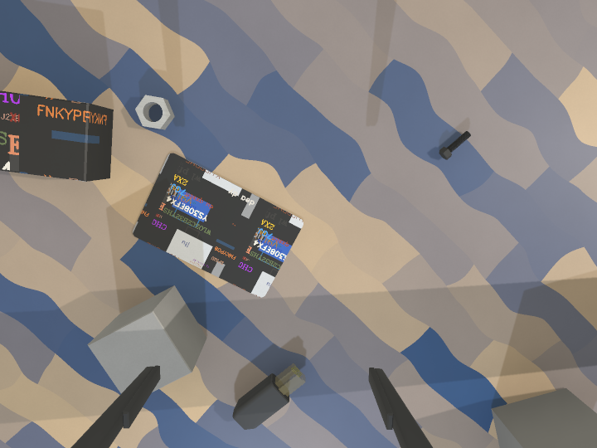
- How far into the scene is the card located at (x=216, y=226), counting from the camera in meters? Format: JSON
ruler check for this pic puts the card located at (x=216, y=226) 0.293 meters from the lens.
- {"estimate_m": 0.293}
